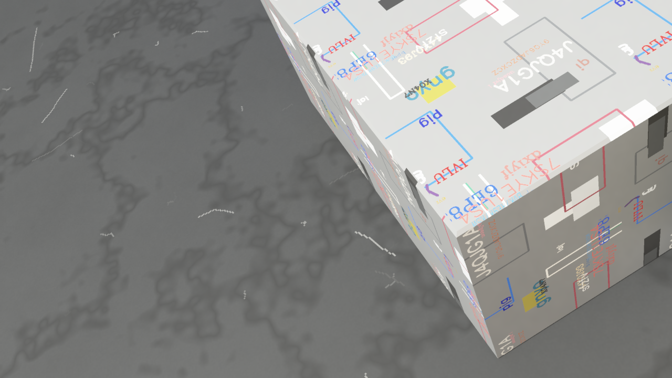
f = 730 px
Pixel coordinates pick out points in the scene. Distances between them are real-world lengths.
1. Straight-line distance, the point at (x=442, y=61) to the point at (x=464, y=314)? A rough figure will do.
about 3 in
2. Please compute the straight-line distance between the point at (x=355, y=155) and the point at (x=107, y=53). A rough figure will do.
about 6 in
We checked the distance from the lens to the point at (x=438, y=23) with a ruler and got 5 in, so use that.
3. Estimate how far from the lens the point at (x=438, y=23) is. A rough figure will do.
5 in
